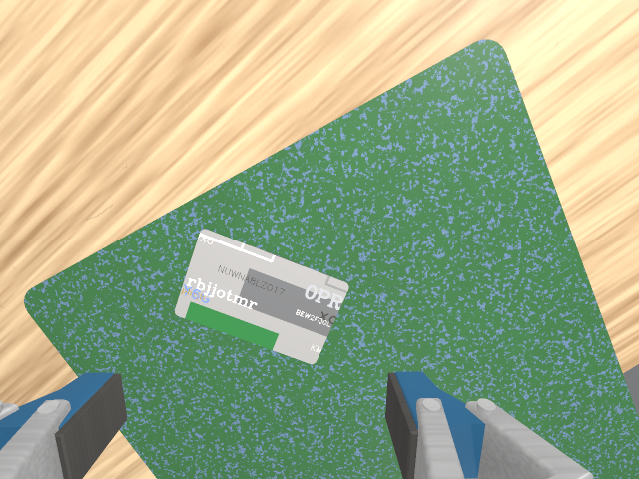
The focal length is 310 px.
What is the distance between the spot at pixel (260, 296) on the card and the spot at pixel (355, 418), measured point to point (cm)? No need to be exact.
10 cm
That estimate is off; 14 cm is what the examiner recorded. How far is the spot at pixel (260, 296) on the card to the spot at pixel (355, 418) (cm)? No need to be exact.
14 cm
